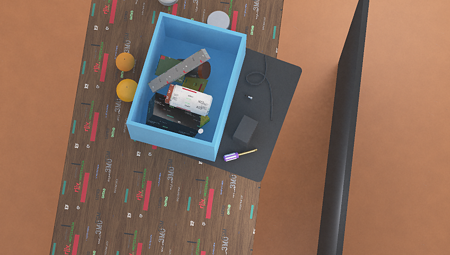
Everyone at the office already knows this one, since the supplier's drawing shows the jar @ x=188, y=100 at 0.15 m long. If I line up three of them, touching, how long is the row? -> That comes to 0.45 m.
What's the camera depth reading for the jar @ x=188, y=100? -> Depth: 4.05 m.
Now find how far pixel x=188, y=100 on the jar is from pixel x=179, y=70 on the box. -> I get 0.1 m.
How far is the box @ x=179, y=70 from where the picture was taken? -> 4.05 m.
